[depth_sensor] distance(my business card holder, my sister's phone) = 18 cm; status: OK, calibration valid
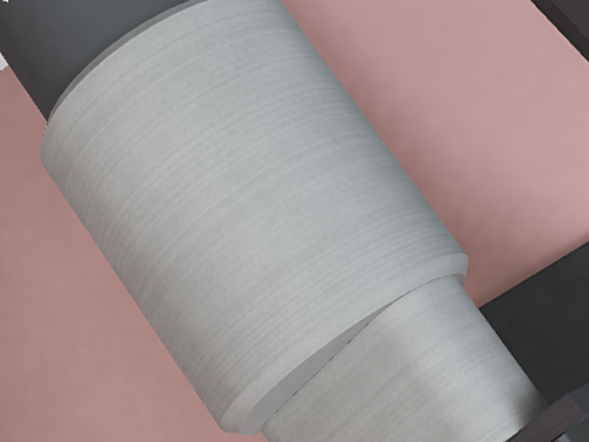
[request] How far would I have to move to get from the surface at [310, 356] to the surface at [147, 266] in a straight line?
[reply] 4 cm
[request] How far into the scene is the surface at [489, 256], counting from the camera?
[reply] 56 cm
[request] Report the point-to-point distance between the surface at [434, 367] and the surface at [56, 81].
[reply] 10 cm
